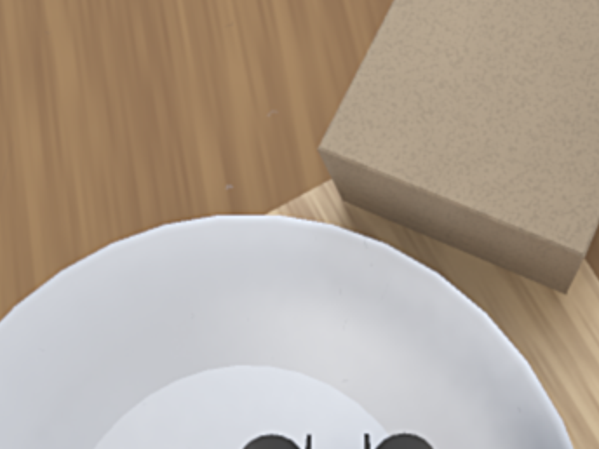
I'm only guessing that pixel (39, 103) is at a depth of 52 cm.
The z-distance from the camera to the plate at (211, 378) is 26.8 cm.
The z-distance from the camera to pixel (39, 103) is 31.9 cm.
